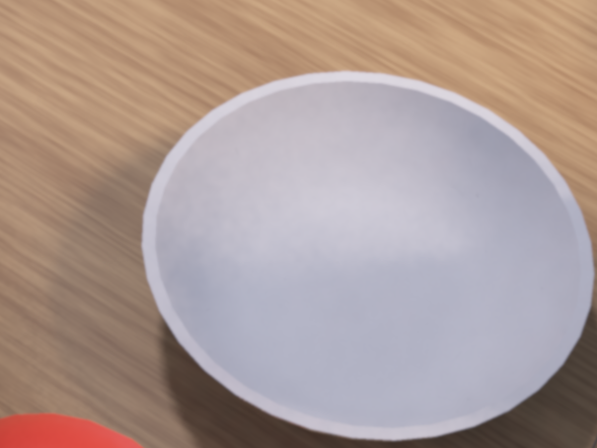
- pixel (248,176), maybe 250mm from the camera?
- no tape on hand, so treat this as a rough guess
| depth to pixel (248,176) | 511mm |
